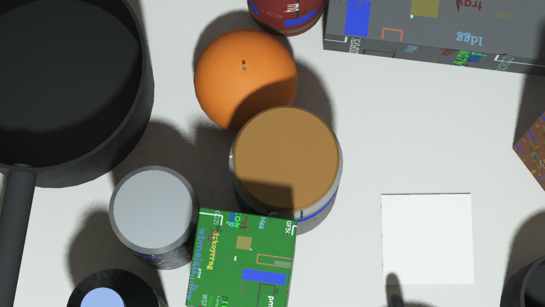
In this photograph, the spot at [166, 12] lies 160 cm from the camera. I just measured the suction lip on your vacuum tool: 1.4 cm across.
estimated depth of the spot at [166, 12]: 160 cm
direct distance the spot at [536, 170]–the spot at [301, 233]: 27 cm
